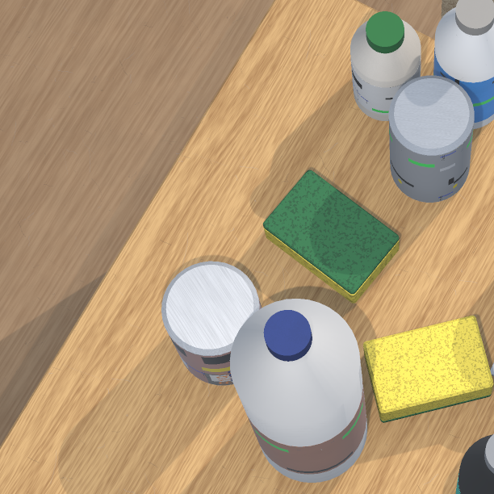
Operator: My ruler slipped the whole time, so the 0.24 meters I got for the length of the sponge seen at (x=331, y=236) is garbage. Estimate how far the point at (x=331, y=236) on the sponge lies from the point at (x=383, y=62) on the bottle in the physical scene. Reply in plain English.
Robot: Just about 0.15 meters.
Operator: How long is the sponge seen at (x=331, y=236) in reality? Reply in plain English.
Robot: close to 0.1 meters
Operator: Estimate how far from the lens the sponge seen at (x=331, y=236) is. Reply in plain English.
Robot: Roughly 1.44 meters.
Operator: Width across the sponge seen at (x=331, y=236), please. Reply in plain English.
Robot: I'd say 0.07 meters.
